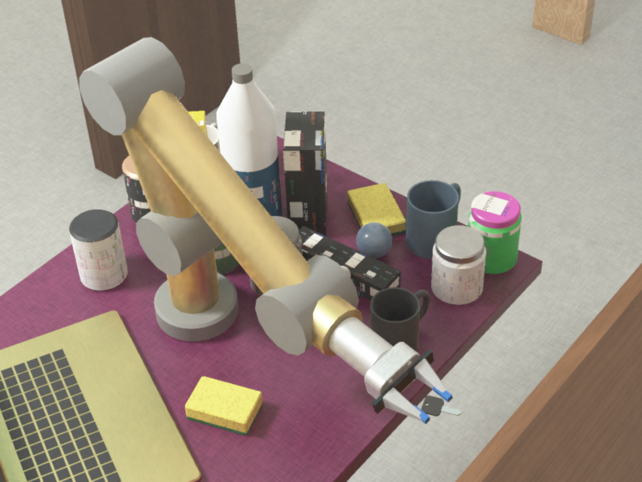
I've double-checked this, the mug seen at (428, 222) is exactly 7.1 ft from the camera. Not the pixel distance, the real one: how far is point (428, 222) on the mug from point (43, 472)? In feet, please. 2.7 ft
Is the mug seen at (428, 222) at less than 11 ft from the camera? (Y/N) Y
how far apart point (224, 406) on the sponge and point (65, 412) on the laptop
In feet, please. 0.9 ft
